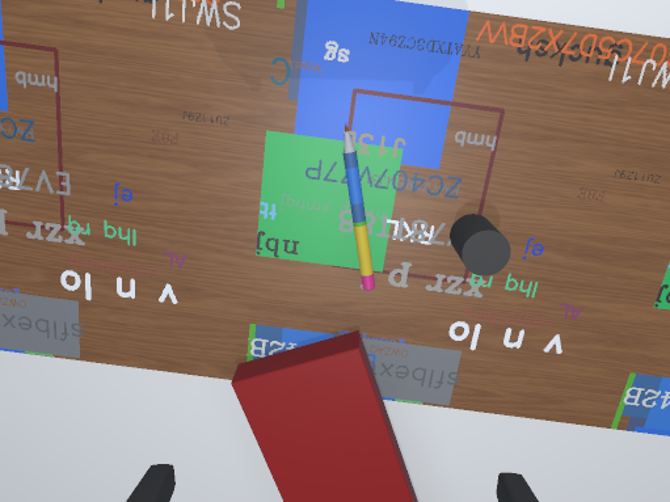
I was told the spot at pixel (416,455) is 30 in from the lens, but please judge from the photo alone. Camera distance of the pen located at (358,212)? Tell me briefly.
13.4 in from the camera.
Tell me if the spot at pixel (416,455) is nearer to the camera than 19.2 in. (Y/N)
Y
